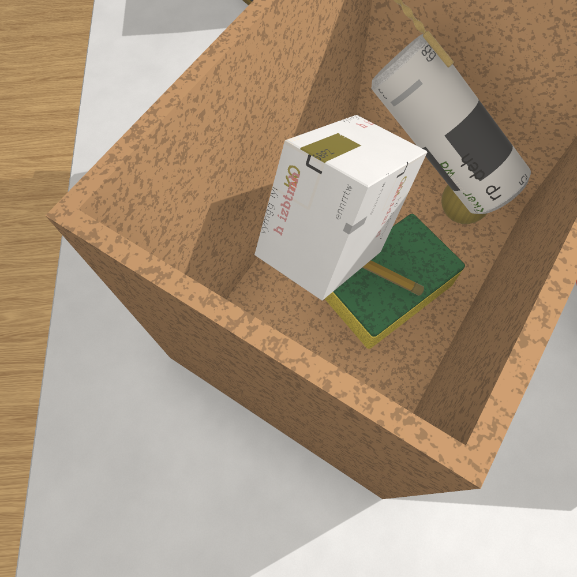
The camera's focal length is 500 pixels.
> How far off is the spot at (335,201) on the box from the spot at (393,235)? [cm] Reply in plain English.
The spot at (335,201) on the box and the spot at (393,235) are 13.7 cm apart.
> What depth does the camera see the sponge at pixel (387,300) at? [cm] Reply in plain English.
The camera is separated from the sponge at pixel (387,300) by 38.5 cm.
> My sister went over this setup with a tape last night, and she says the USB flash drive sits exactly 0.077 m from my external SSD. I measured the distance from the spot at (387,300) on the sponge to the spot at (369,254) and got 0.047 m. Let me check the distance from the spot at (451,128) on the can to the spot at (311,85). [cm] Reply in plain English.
The spot at (451,128) on the can and the spot at (311,85) are 10.7 cm apart.
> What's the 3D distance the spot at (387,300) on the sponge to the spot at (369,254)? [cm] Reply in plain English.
Going straight from the spot at (387,300) on the sponge to the spot at (369,254) covers 4.7 cm.
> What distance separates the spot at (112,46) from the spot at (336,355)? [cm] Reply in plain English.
The segment joining the spot at (112,46) and the spot at (336,355) has a length of 44.3 cm.
